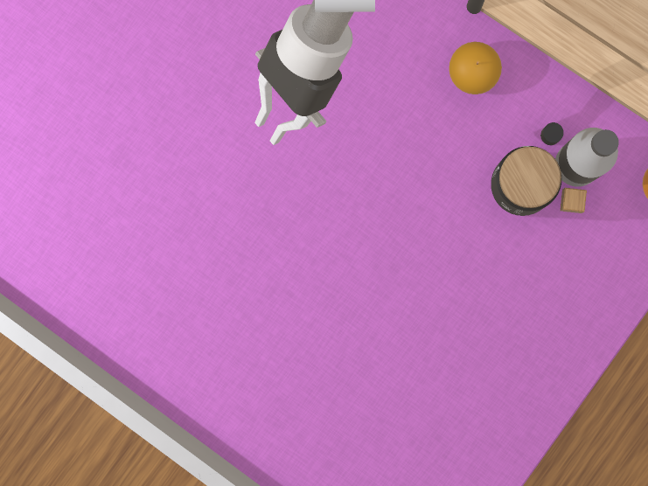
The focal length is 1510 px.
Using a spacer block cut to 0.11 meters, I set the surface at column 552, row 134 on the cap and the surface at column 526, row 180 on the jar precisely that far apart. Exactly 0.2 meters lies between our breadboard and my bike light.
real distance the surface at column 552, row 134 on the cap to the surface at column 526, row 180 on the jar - 0.11 meters.
